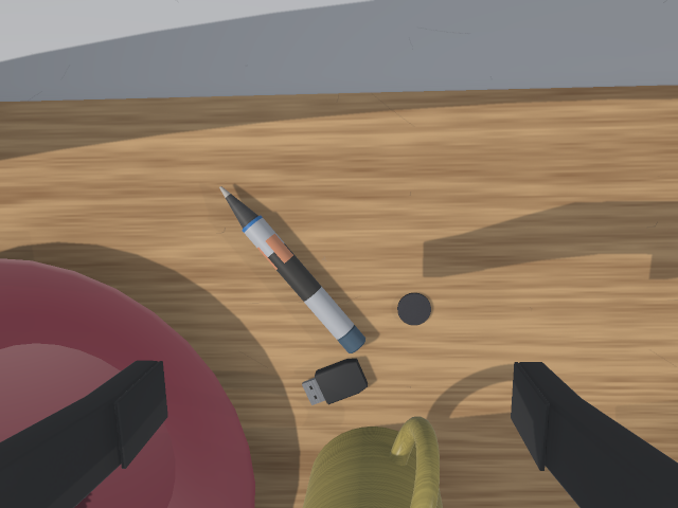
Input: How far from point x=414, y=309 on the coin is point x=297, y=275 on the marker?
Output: 67 millimetres.
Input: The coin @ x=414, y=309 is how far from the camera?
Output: 245 millimetres.
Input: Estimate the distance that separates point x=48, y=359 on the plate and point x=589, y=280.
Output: 306 millimetres.
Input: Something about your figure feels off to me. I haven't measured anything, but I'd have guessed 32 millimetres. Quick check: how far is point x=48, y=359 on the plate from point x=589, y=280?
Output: 306 millimetres.
